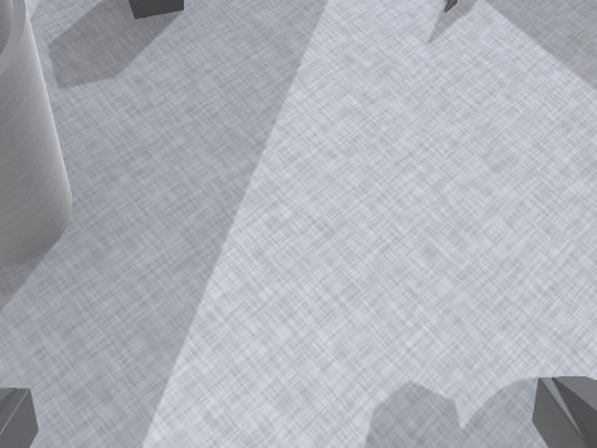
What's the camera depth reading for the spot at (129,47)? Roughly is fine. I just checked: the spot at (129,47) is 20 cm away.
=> 20 cm
